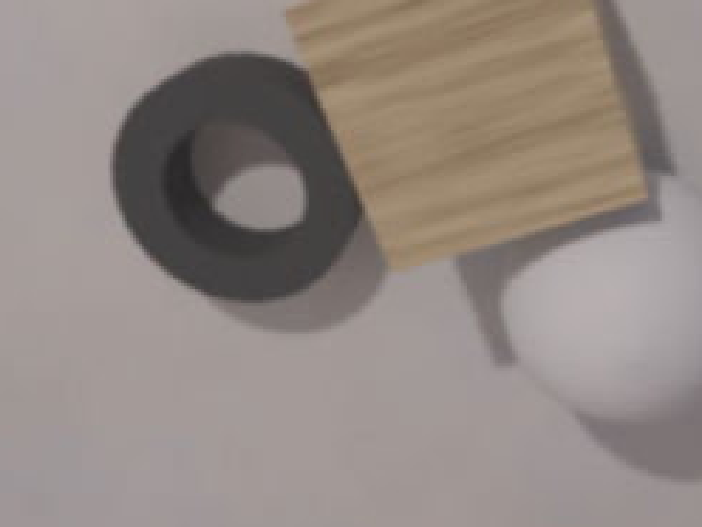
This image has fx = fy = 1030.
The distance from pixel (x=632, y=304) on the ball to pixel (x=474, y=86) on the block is 2 inches.
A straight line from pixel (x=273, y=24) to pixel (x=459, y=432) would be 4.5 inches long.
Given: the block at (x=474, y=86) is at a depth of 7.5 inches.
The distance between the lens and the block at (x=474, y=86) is 7.5 inches.
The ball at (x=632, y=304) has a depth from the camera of 7.8 inches.
